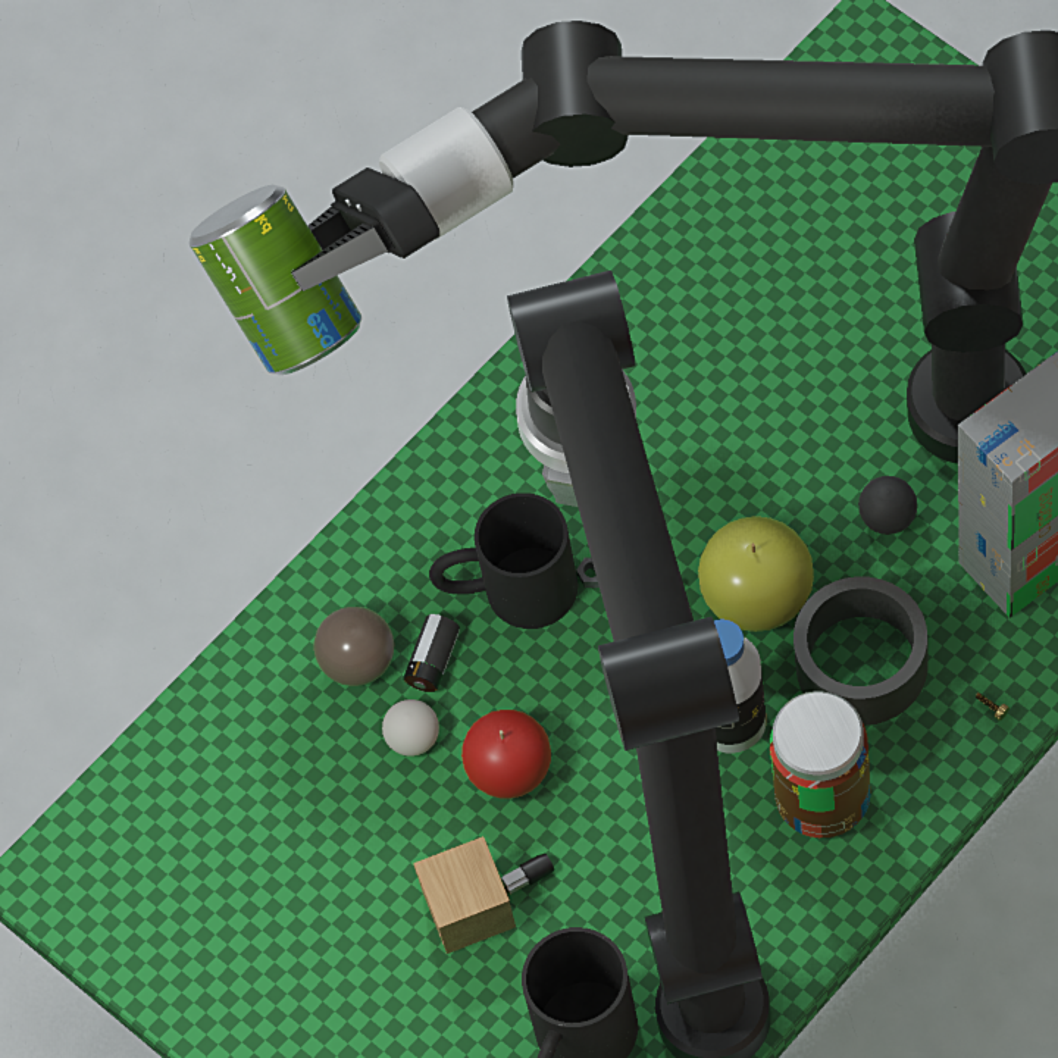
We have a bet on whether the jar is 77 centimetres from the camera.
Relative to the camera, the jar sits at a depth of 293 centimetres.
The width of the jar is 7 centimetres.
